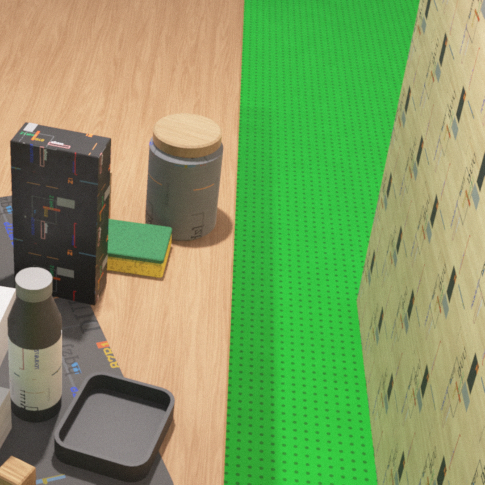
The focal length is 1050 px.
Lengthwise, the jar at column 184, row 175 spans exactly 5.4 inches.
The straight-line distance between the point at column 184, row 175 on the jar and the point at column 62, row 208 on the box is 6.3 inches.
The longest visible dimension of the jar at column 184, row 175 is 5.4 inches.
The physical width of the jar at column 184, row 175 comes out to 3 inches.
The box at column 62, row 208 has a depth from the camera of 39 inches.
